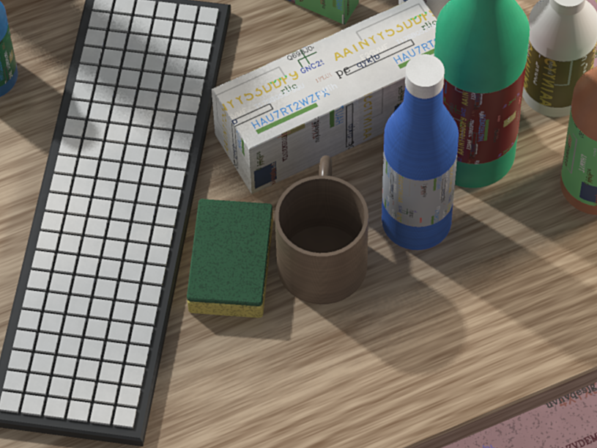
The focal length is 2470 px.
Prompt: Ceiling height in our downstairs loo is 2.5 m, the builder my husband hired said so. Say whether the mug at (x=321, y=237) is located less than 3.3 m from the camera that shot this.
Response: Yes

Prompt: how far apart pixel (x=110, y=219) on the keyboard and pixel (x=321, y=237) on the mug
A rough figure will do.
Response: 0.2 m

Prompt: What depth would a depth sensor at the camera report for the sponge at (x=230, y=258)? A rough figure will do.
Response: 2.1 m

